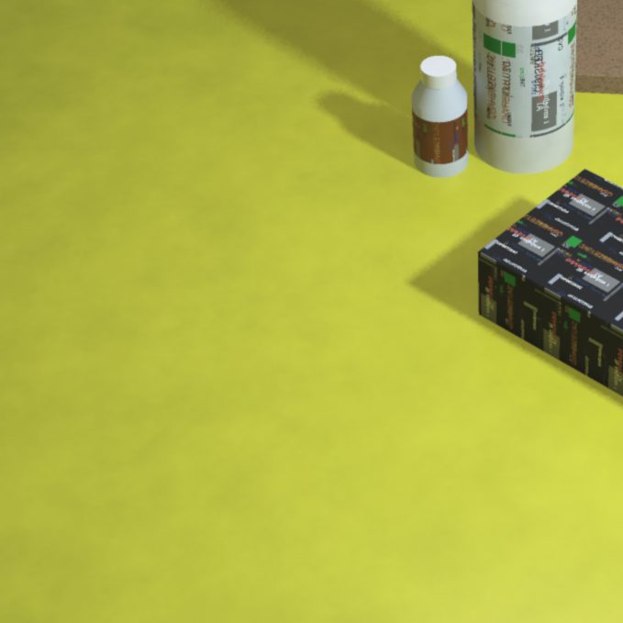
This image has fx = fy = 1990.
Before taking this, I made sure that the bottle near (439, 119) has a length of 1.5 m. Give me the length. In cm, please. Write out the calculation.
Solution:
1.5 m can't be right, so I'll go by the picture.
Depth: about 170.7 cm
Opposite edges: (437, 56), (442, 177)
Span in pixels = sqrt((442 - 437)^2 + (177 - 56)^2) = 121 px
True span = depth * span in pixels / focal length = 170.7 * 121 / 1990 = 10.4 cm
